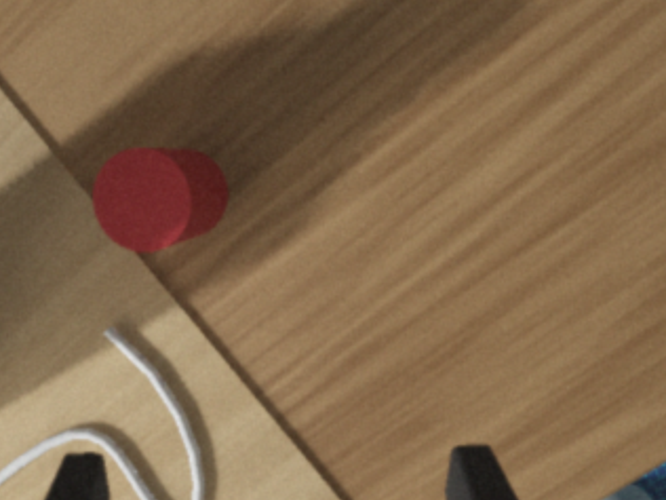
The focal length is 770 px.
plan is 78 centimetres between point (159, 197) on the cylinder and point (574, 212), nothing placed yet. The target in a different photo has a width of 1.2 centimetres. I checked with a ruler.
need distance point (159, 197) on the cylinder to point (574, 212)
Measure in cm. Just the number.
12.9
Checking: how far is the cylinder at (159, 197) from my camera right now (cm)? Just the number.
22.4
